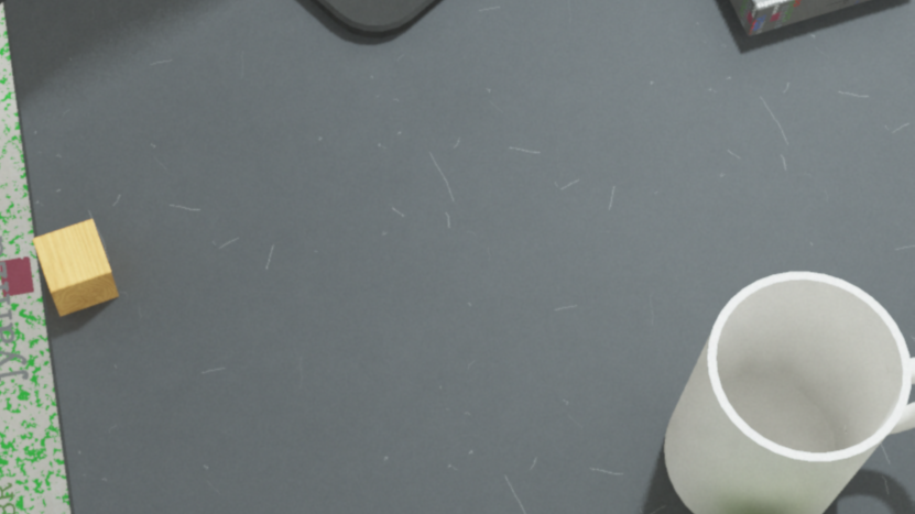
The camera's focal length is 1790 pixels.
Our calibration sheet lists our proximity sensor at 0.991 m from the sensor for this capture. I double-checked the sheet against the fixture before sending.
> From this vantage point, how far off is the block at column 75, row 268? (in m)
0.799 m
